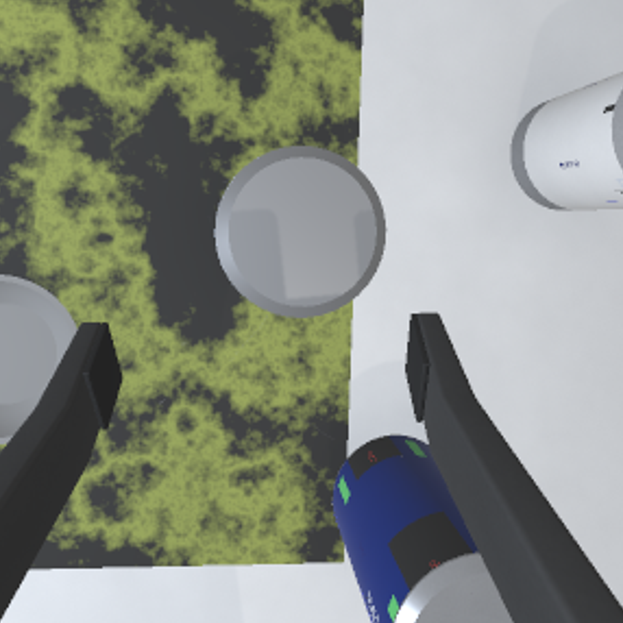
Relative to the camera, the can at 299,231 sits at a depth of 177 mm.
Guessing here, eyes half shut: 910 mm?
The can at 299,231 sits 177 mm from the camera.
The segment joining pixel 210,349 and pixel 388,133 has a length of 148 mm.
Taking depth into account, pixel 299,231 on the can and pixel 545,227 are 202 mm apart.
